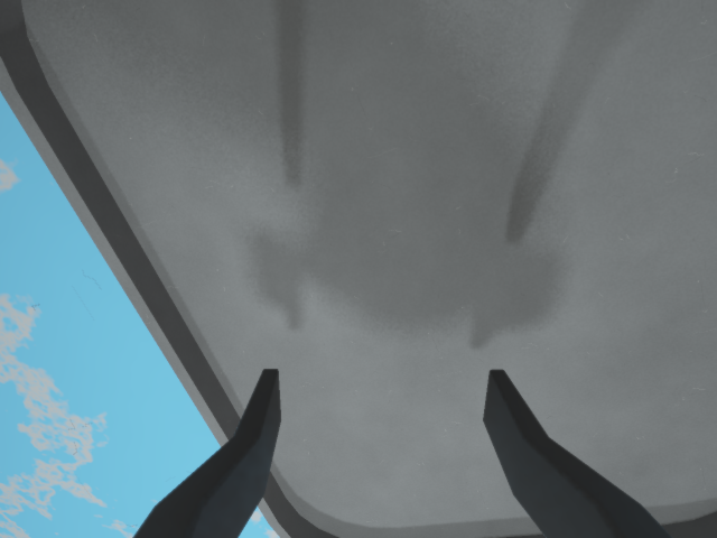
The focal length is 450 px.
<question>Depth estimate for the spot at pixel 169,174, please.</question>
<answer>The camera is 15.4 centimetres from the spot at pixel 169,174.</answer>
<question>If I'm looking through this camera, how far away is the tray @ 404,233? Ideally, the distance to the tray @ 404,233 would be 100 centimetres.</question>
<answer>I'd say 15.3 centimetres.</answer>
